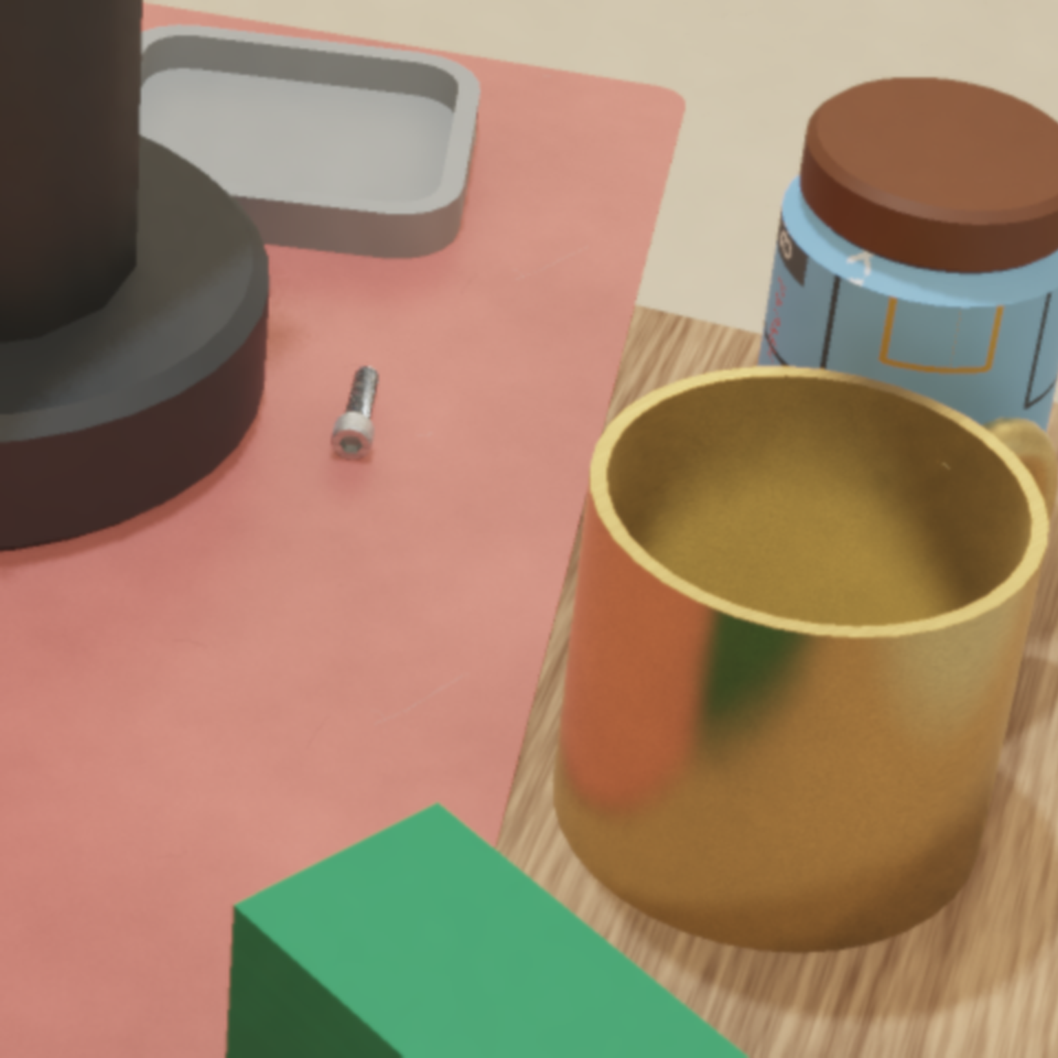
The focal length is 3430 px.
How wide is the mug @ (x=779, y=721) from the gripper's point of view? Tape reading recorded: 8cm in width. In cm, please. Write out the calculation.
Real size ≈ 8.0 cm (as stated)
Answer: 8.0 cm
